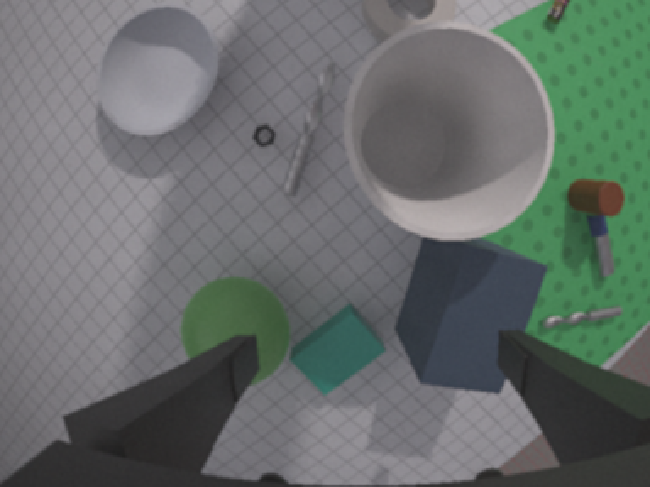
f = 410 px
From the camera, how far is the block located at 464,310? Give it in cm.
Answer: 19 cm.
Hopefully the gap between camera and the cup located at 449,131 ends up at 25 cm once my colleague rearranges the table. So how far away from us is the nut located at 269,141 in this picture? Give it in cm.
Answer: 24.5 cm.
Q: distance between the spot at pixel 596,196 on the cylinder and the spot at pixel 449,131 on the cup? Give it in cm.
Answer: 10.7 cm.
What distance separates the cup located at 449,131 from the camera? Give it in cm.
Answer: 23.6 cm.
